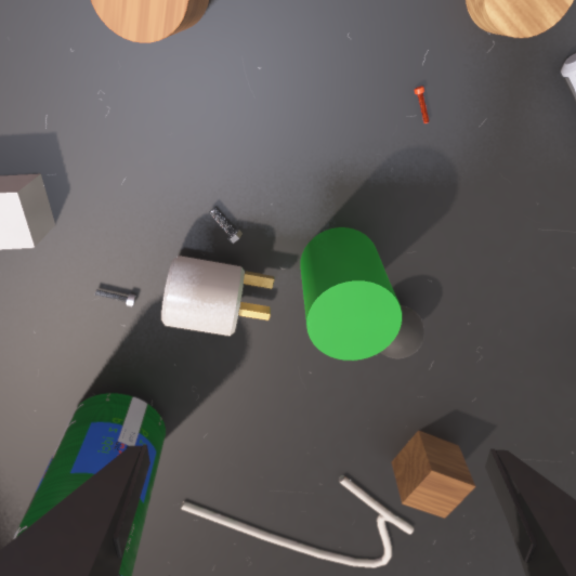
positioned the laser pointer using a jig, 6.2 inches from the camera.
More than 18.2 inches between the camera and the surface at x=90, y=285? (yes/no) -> No
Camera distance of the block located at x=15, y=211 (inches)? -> 10.1 inches
